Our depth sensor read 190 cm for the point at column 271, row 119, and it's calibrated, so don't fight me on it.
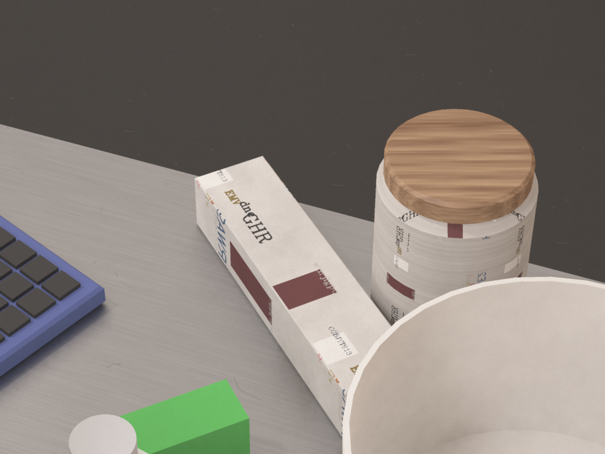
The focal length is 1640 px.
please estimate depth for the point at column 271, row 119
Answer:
190 cm
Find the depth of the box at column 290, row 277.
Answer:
70.9 cm
